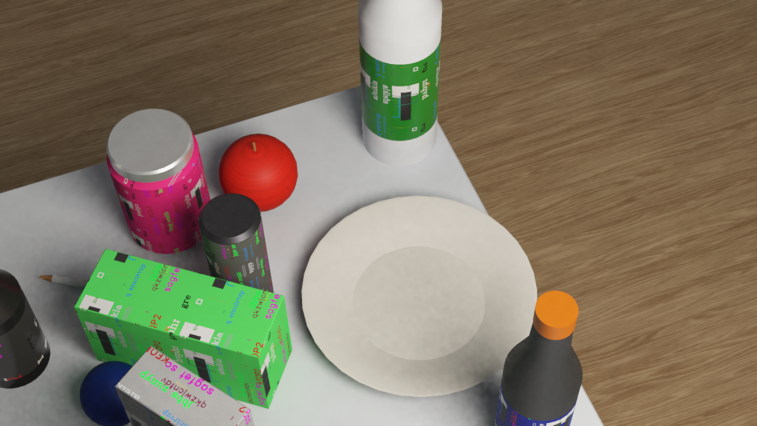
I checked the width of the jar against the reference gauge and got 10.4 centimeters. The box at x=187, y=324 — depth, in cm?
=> 123.7
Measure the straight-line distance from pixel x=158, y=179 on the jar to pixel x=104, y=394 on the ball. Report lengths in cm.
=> 24.6
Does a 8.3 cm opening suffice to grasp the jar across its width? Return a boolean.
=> False
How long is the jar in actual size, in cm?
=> 18.4
